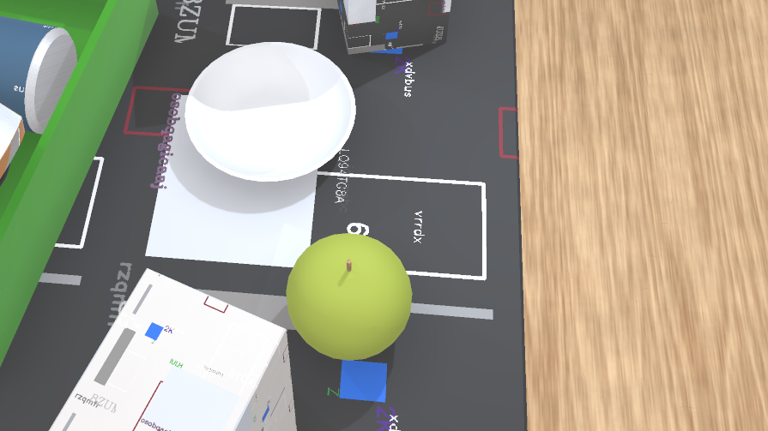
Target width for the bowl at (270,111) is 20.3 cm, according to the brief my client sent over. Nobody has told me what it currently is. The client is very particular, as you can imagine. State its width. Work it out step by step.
Distance from the camera ≈ 72.5 cm
Edges: (185, 111), (355, 111)
Apparent span = 355 - 185 = 170 px
Focal length ≈ 1070 px
Real span = distance from the camera · apparent span / focal length = 72.5 · 170 / 1070 = 11.5 cm
